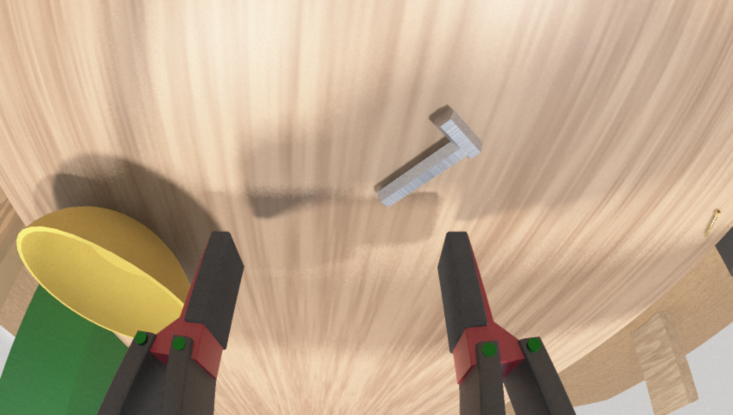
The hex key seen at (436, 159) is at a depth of 13 centimetres.
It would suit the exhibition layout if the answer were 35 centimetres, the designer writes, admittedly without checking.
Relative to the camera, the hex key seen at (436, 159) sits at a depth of 13 centimetres.
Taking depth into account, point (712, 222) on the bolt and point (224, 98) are 28 centimetres apart.
